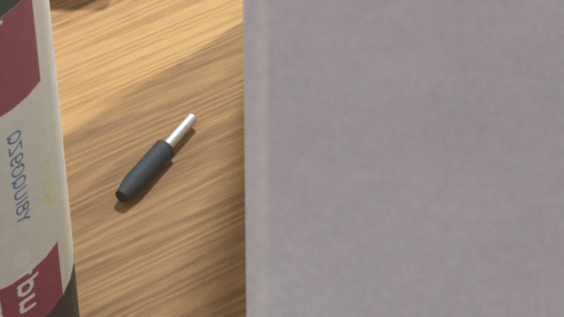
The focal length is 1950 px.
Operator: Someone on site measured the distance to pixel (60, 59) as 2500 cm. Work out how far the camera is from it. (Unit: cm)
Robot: About 69.3 cm, going by the photo. Is 2500 cm a typo?
